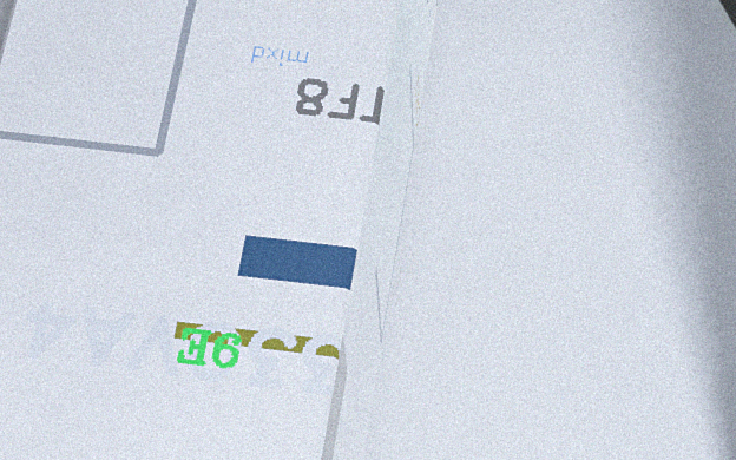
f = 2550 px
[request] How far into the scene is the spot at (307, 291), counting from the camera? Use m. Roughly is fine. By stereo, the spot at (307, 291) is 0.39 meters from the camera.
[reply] I'll go with the given 0.39 meters.
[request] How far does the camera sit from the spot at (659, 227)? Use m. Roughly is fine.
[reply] It's 0.46 meters away.
